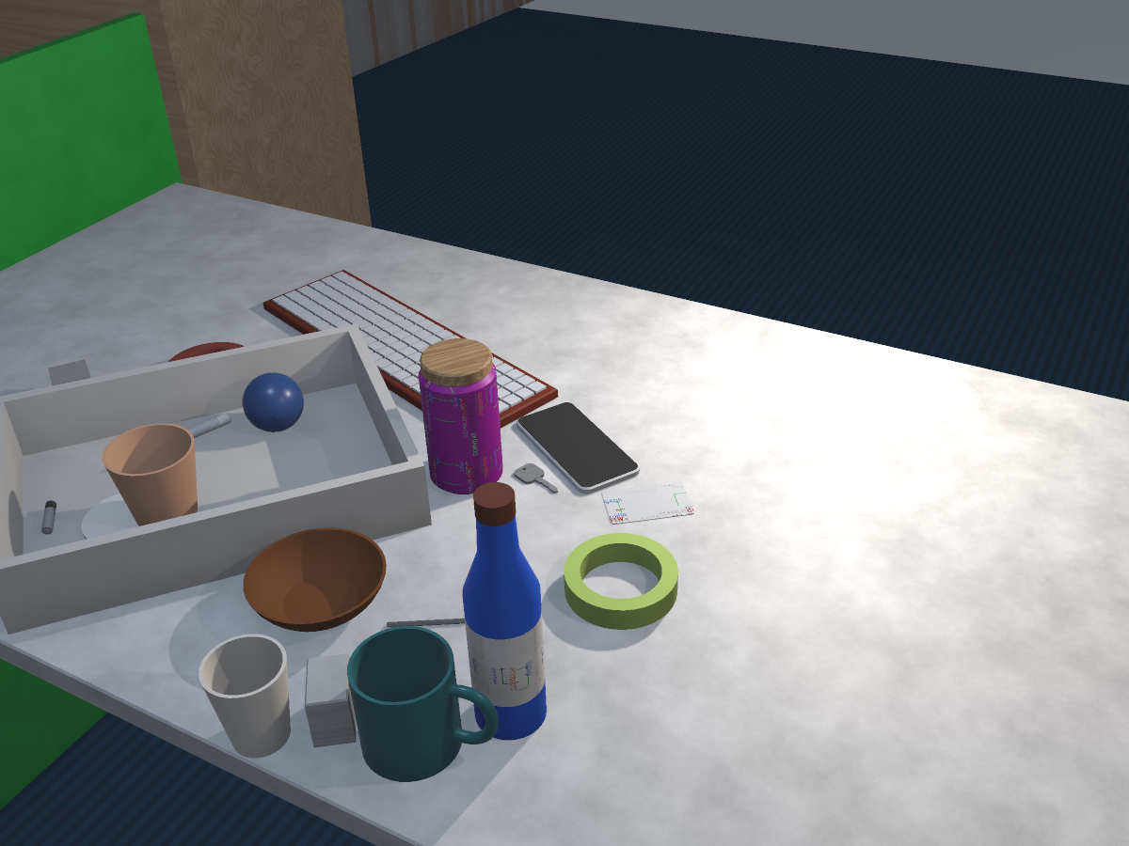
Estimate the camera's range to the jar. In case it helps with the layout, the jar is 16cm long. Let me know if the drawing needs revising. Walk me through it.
Real size = 16.0 cm (as stated)
Edges: (455, 338), (465, 494)
Apparent size = √((465 − 455)² + (494 − 338)²) = 156 px
Focal length ≈ 1150 px
Depth = focal length × real size ÷ apparent size = 1150 × 16.0 ÷ 156 = 117.9 cm
